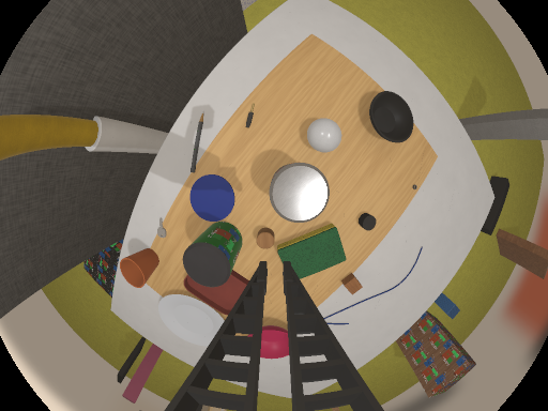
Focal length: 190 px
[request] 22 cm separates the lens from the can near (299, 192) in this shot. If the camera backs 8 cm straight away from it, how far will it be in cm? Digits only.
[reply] 30
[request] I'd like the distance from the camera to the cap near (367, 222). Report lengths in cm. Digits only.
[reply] 32
